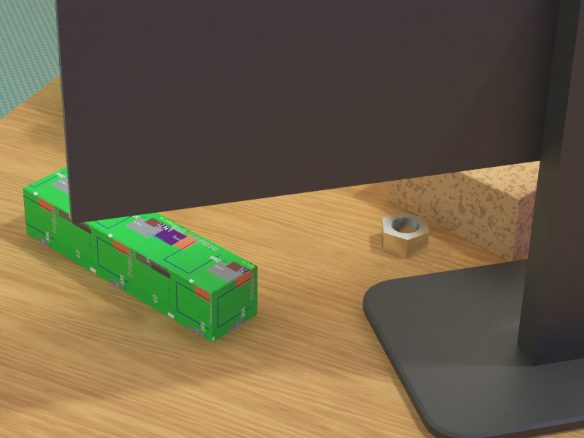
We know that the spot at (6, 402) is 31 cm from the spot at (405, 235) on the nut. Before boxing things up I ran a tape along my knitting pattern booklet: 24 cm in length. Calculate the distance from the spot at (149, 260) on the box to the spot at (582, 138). 30.2 cm.
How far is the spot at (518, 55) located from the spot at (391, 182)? 28.1 cm.
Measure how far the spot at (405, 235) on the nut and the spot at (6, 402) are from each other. 31 cm.
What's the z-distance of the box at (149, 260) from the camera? 103.7 cm.
